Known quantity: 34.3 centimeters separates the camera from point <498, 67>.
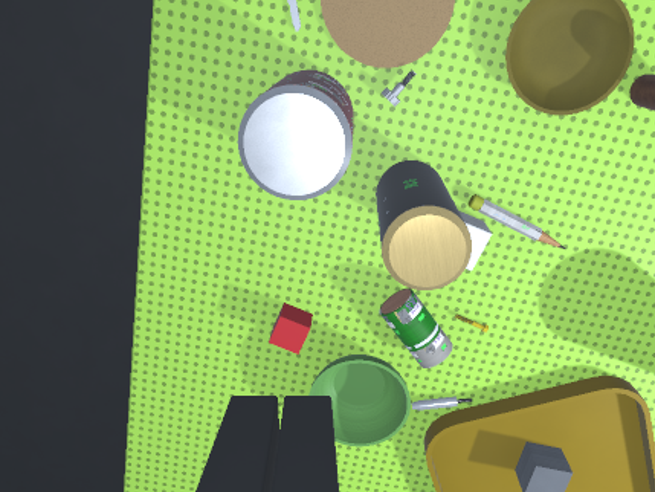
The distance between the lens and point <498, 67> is 34.3 centimeters.
